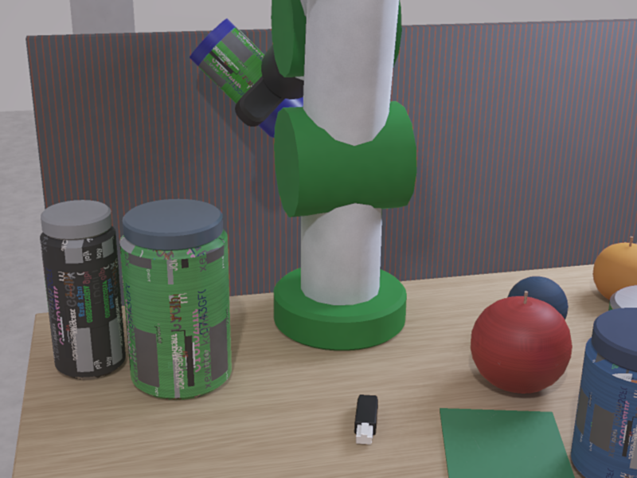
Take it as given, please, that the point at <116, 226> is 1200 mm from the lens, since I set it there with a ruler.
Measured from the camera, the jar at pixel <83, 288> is 723 mm away.
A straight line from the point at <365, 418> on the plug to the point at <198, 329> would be 147 mm long.
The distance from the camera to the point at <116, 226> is 1200 mm.
